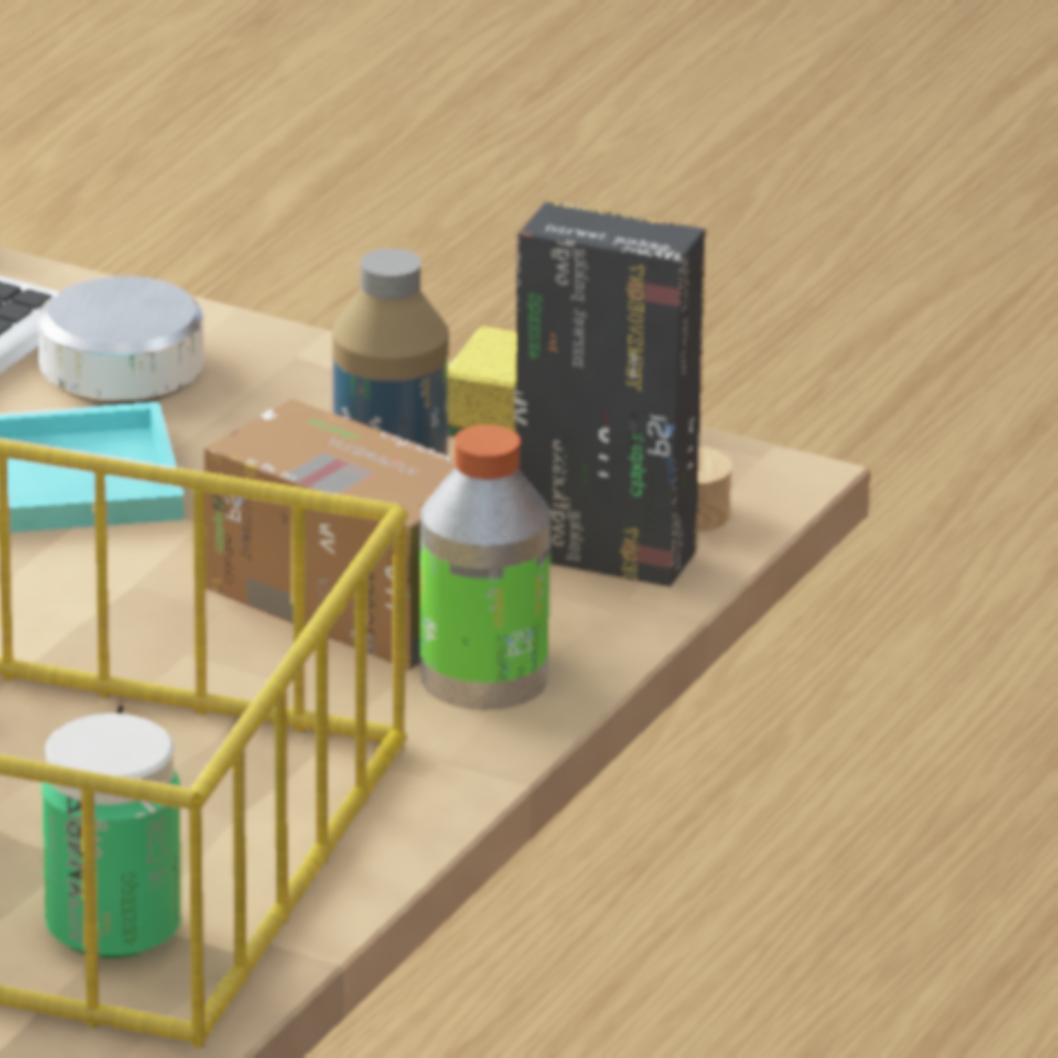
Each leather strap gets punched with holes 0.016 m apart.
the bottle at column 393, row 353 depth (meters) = 3.25
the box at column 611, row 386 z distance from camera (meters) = 3.18
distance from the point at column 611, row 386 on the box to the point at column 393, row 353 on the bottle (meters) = 0.12
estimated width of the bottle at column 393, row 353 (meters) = 0.06
